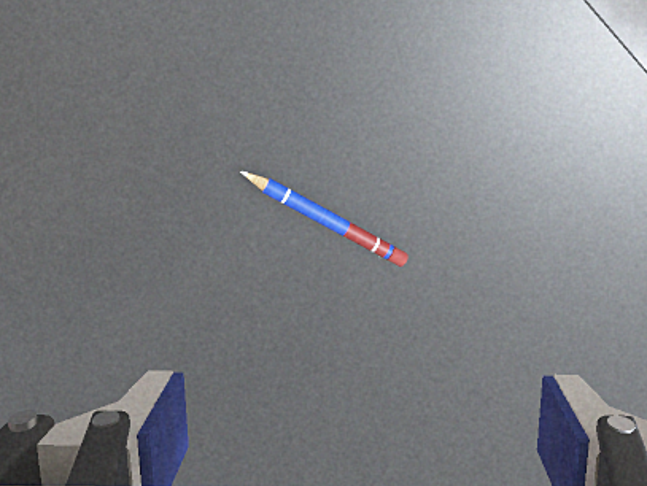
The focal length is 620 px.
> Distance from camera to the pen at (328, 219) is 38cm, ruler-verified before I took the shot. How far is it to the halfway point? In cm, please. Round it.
19
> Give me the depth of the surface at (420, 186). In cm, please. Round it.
38
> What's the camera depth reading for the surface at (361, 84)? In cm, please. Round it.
36
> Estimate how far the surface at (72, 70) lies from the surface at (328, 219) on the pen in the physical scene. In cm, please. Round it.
17
